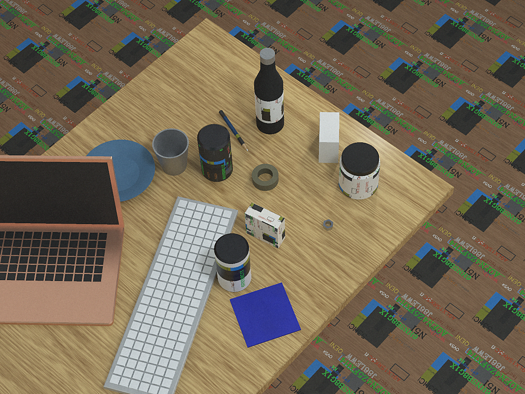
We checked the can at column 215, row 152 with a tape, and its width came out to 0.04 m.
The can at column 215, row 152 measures 0.04 m across.
